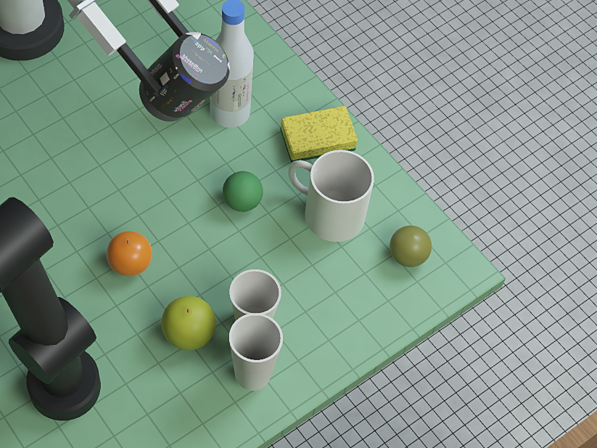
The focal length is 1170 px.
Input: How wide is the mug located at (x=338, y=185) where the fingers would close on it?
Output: Around 0.1 m
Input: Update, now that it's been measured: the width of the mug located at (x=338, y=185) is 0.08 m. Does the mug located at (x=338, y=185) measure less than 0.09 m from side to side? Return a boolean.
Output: True
